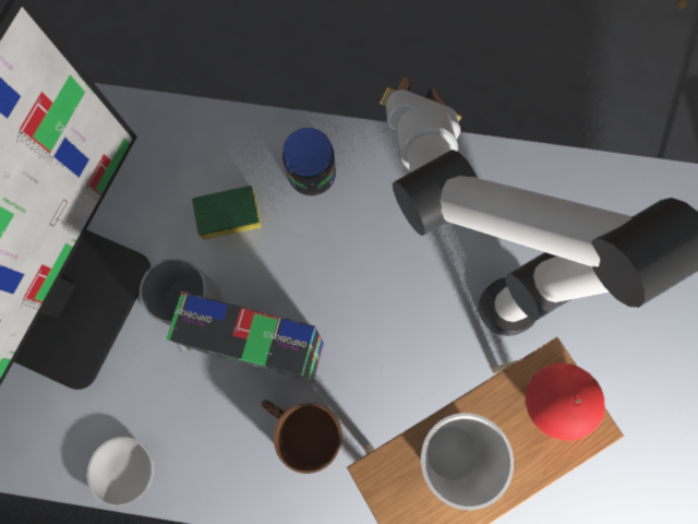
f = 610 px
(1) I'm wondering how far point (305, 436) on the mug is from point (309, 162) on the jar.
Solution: 391 mm.
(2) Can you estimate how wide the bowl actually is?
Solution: 89 mm.
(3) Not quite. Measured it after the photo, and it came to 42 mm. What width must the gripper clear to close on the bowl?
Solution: 42 mm.
